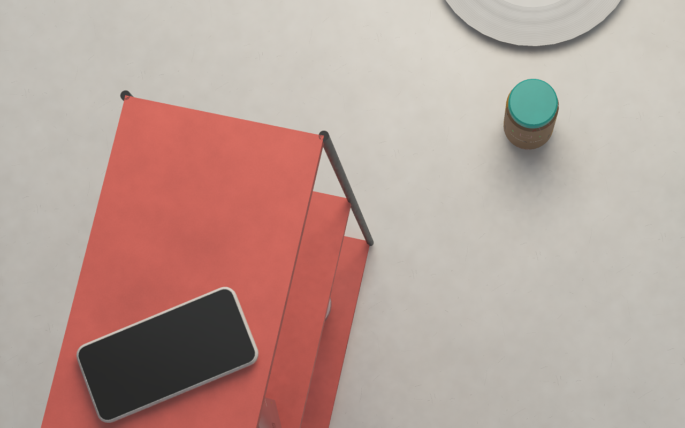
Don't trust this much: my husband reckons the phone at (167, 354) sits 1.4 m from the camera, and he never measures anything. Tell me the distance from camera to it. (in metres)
Roughly 1.163 m.
